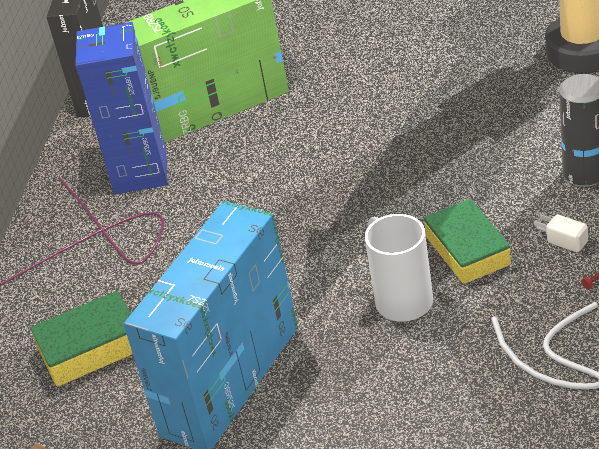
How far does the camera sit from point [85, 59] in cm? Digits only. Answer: 182
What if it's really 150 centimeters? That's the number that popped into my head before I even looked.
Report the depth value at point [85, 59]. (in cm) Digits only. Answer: 182
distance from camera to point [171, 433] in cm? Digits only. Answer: 161
